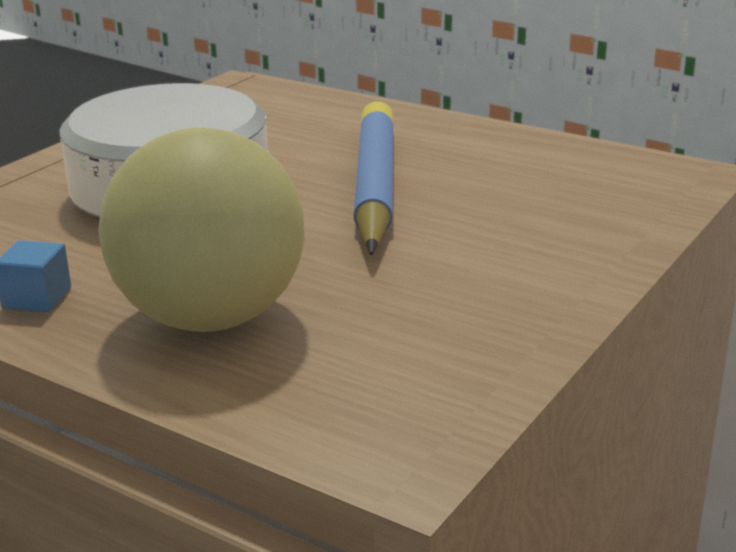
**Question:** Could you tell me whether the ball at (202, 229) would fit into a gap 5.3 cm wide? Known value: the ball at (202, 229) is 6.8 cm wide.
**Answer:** no

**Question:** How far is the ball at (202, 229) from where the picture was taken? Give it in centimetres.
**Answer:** 36 cm

